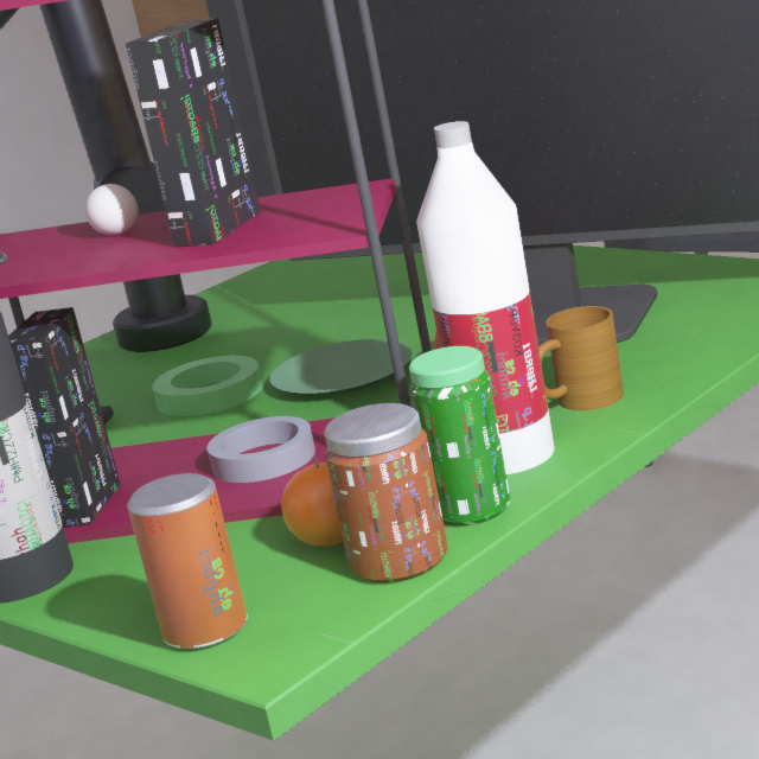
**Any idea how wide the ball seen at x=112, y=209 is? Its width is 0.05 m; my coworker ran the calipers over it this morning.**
0.05 m.

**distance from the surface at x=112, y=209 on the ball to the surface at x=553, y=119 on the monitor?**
0.57 m.

